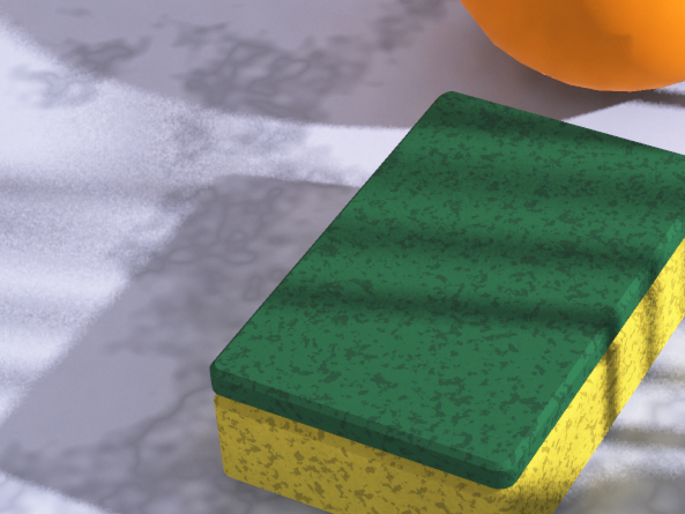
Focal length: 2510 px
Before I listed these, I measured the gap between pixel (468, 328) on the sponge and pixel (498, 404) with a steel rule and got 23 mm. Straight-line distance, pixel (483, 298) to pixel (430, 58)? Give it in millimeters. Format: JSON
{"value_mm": 132}
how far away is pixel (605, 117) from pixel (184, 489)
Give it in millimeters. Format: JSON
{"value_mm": 152}
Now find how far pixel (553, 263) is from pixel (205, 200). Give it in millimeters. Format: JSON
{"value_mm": 107}
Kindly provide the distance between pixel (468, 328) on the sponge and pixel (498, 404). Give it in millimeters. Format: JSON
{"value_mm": 23}
